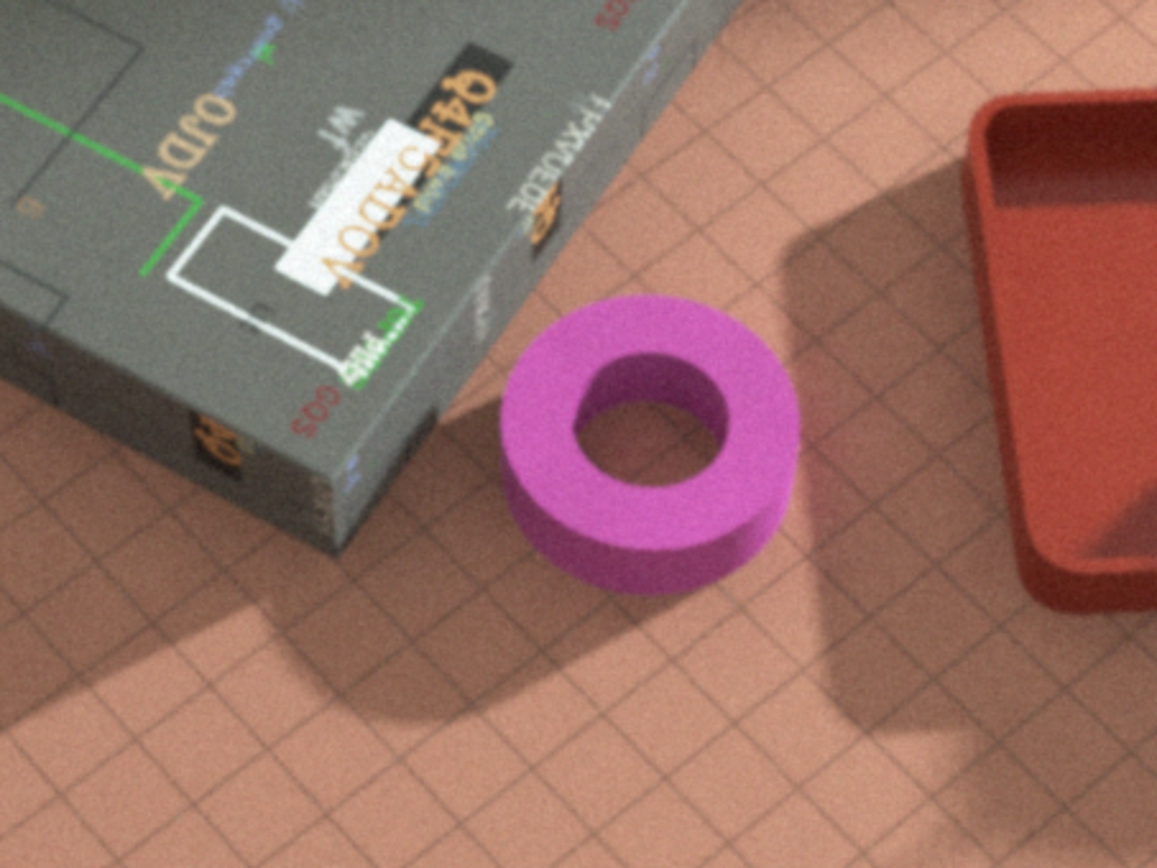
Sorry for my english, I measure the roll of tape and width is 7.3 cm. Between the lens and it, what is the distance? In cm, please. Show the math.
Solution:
Real size = 7.3 cm (from the question)
Edge pixels: (501, 444), (795, 444)
Size in pixels = 795 − 501 = 294 px
Focal length ≈ 3690 px
Distance = focal length × real size / size in pixels = 3690 × 7.3 / 294 = 91.6 cm
